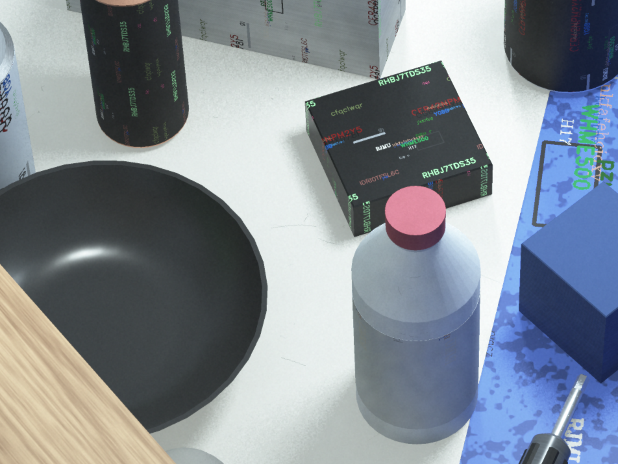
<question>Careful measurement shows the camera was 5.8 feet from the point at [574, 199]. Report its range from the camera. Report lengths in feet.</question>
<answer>5.8 feet</answer>
